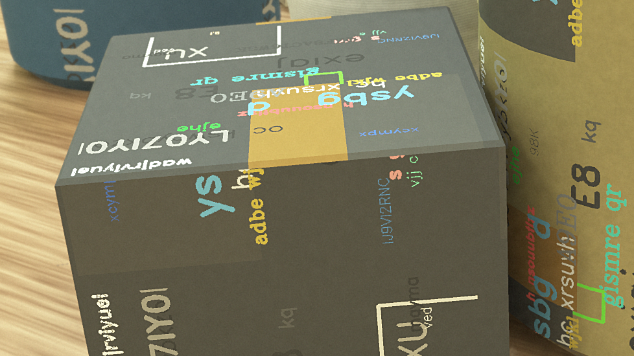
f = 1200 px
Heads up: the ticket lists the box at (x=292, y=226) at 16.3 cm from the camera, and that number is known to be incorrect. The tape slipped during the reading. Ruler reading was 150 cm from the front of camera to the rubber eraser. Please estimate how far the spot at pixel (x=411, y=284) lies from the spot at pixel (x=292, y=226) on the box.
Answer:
Roughly 2.2 cm.
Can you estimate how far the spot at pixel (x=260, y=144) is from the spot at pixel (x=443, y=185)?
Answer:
The distance is about 2.9 cm.
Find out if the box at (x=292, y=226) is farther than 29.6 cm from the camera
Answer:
no
